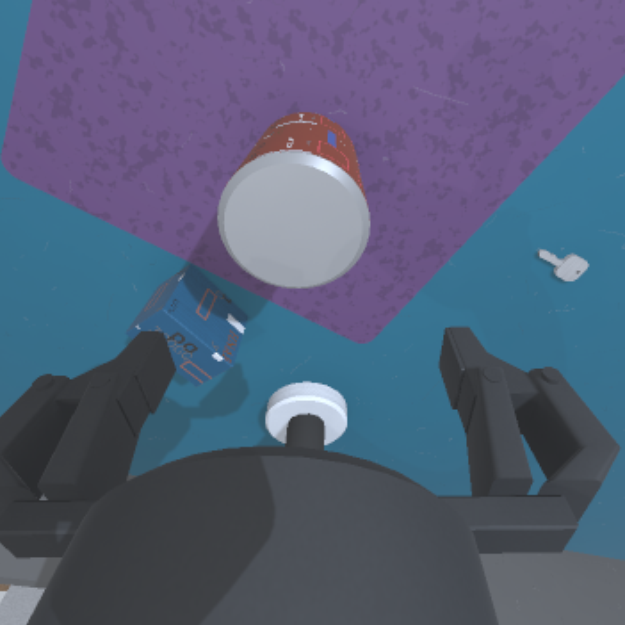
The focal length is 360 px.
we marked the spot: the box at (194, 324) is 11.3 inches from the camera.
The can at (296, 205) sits 6.3 inches from the camera.
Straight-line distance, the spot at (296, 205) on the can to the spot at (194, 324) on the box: 6.3 inches.
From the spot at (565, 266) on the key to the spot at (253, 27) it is 12 inches.
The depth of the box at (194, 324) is 11.3 inches.
